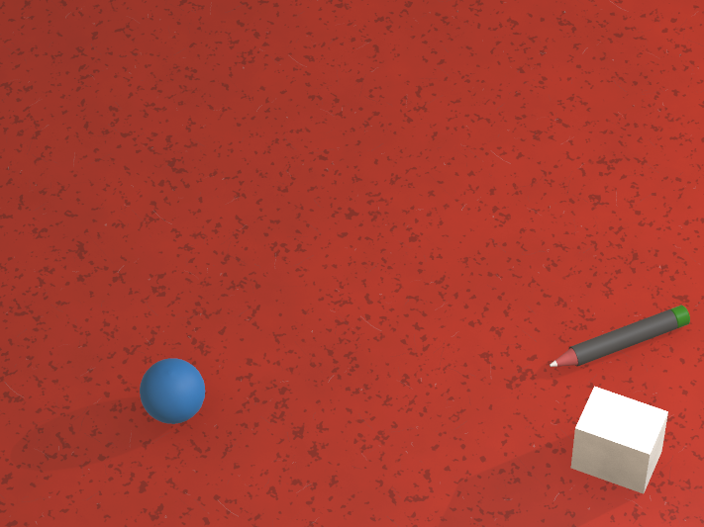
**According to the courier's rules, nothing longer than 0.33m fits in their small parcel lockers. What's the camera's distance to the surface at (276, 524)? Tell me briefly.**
Close to 1.6m.

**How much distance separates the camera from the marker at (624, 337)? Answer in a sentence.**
It's roughly 1.67m from the lens.

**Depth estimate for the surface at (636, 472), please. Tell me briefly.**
1.6m or so.

